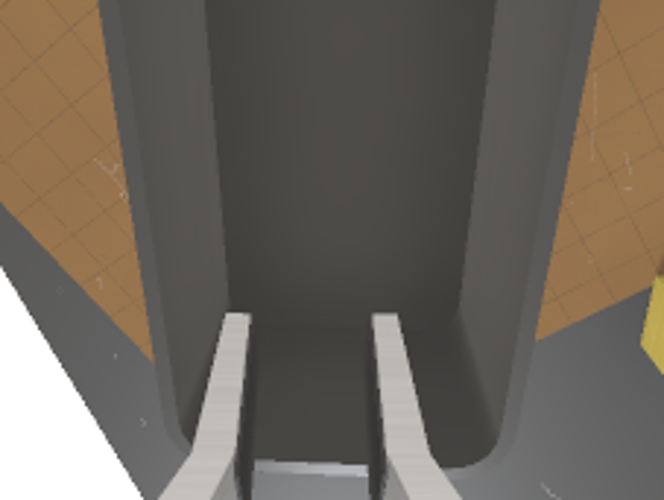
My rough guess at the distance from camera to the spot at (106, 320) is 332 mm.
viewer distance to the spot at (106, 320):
259 mm
